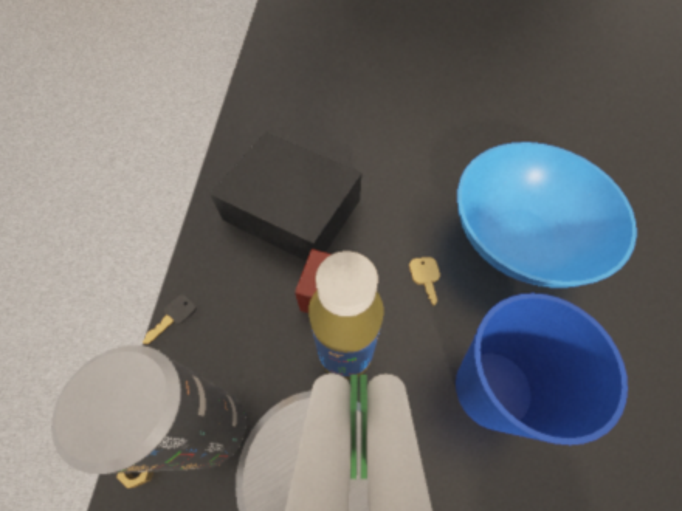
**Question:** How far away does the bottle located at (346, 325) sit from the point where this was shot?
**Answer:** About 194mm.

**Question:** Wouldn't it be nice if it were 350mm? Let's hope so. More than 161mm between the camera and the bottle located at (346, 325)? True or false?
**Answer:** True.

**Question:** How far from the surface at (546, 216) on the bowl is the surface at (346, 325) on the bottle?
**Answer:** About 275mm.

